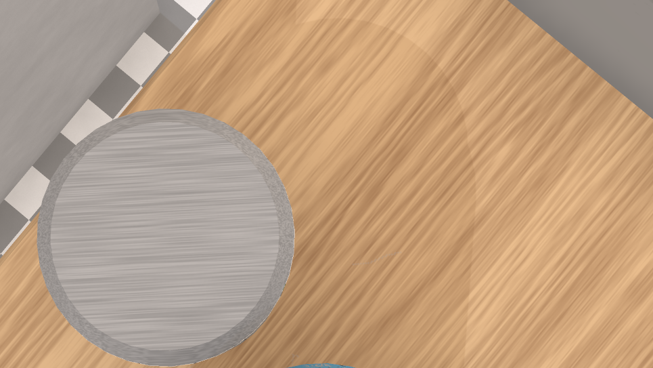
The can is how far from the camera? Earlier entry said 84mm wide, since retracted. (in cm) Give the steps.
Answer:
True size ≈ 6.5 cm
Endpoints: (39, 255), (292, 219)
Size in pixels = √((292 − 39)² + (255 − 219)²) = 256 px
Focal length ≈ 1610 px
Depth = focal length × true size ÷ size in pixels = 1610 × 6.5 ÷ 256 = 40.9 cm
